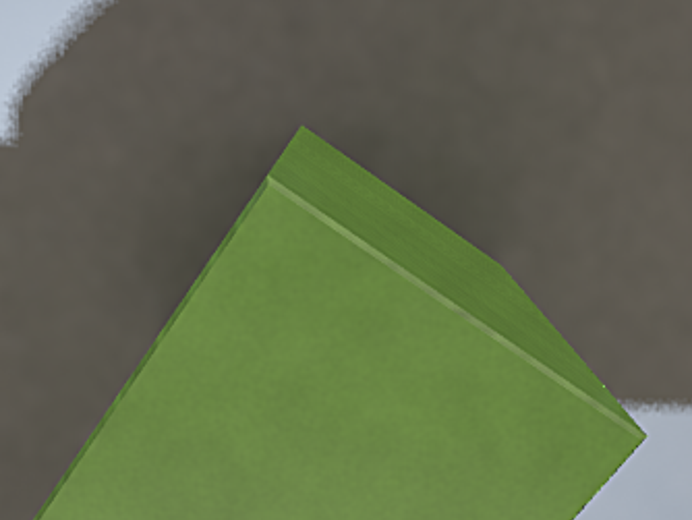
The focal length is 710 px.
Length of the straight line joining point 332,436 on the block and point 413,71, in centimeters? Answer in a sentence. As the crow flies, point 332,436 on the block to point 413,71 is 7 cm.
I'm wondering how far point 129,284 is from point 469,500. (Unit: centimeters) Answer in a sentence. Taking depth into account, point 469,500 and point 129,284 are 7.8 cm apart.
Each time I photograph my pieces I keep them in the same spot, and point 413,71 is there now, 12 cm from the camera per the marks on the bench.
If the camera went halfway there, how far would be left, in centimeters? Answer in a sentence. Going by the figure you gave, it's 6 cm.
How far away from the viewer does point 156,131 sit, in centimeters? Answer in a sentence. The distance from the camera to point 156,131 is 12.2 cm.
